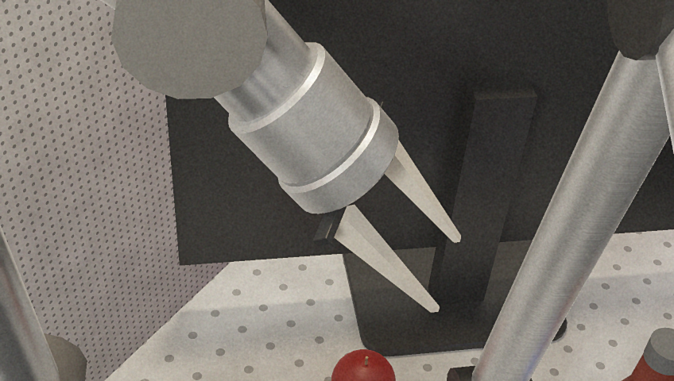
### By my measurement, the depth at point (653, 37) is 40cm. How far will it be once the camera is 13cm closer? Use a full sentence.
It works out to 27cm.

